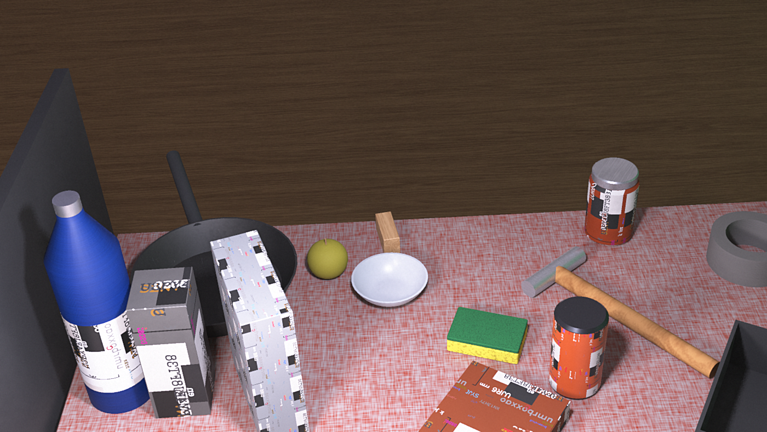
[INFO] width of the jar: 0.071m
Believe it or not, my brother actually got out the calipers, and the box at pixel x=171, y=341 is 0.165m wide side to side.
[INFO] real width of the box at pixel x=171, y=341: 0.165m
